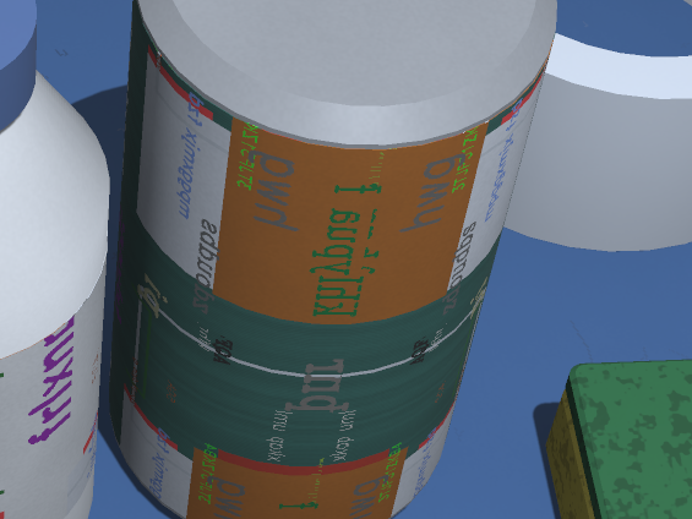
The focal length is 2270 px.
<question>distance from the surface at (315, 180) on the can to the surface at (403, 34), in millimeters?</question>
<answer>I get 26 mm.</answer>
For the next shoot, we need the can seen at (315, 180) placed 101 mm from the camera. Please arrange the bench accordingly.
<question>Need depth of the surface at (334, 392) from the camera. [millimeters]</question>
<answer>Depth: 381 mm.</answer>
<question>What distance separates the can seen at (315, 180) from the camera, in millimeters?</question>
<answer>The camera is 338 mm from the can seen at (315, 180).</answer>
